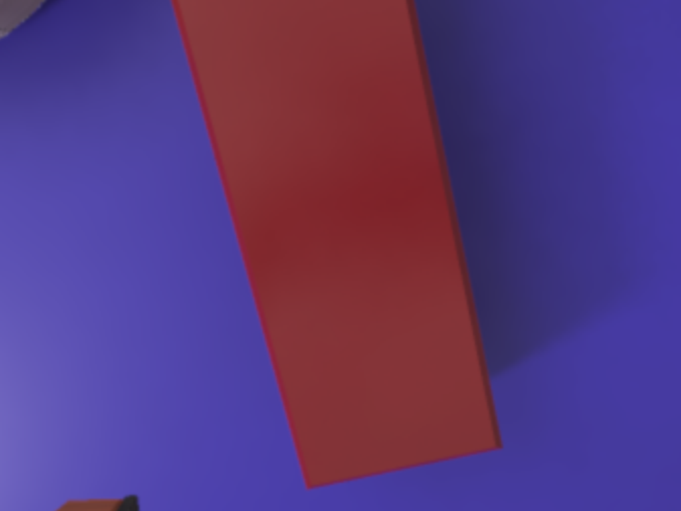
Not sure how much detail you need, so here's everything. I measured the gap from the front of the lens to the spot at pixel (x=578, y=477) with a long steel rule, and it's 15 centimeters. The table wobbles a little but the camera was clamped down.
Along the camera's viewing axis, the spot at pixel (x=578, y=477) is 15 centimeters out.
